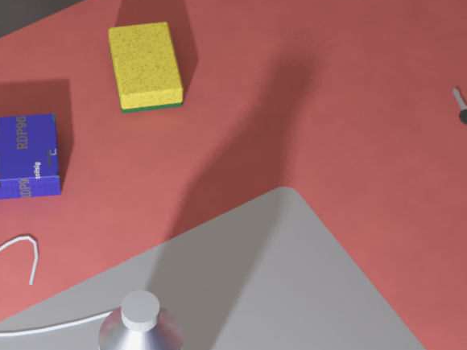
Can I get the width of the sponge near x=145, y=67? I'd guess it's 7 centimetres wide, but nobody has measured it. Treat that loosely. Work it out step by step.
Depth ≈ 124.9 cm
Opposite edges: (115, 73), (176, 61)
Size in the image = √((176 - 115)² + (73 - 61)²) = 62 px
Focal length ≈ 1190 px
Actual size = depth × size in the image / focal length = 124.9 × 62 / 1190 = 6.5 cm
